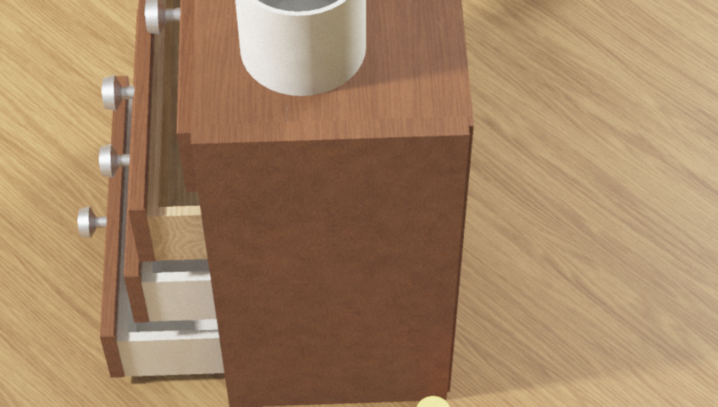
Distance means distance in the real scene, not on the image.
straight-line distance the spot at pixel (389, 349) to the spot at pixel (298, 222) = 0.2 metres
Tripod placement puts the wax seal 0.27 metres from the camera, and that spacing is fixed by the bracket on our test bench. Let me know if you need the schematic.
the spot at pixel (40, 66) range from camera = 1.6 metres
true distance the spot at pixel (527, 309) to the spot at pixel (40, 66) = 0.53 metres
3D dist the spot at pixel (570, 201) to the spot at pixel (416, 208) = 0.39 metres
